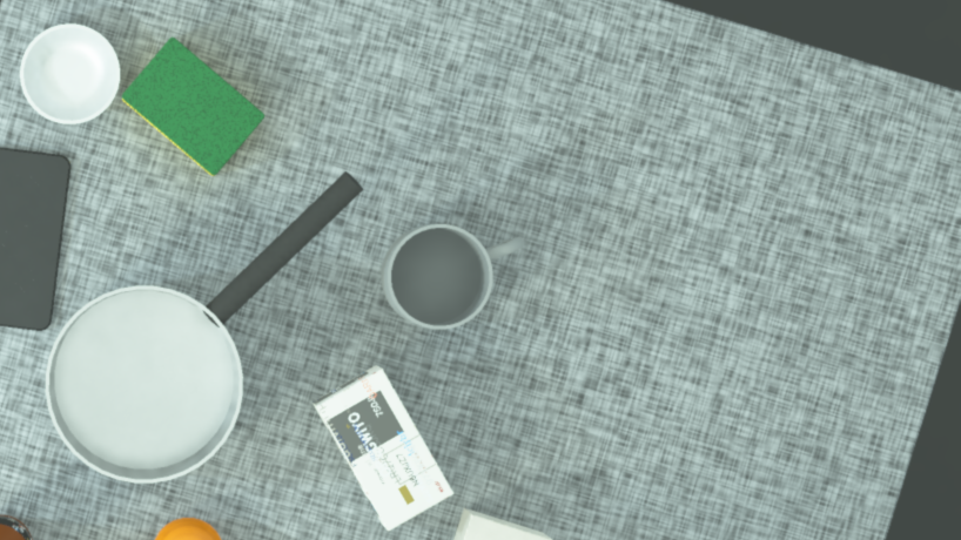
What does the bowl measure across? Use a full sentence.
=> For the bowl, the width is 0.09 m.
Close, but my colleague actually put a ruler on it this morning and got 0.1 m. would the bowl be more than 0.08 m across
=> Yes.
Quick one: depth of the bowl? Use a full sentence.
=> The camera is separated from the bowl by 3.44 m.
